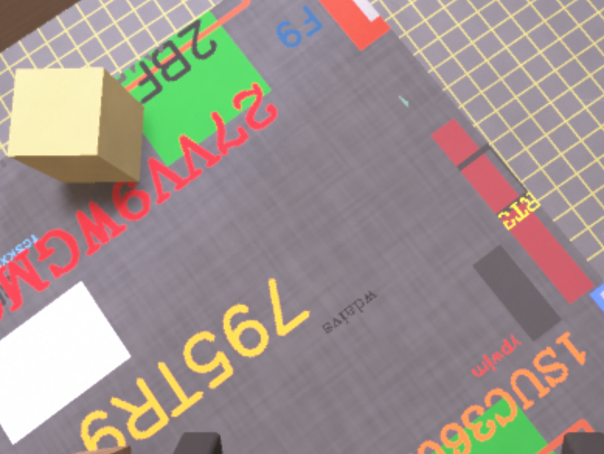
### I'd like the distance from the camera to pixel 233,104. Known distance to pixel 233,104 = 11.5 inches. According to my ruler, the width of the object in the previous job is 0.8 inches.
11.5 inches

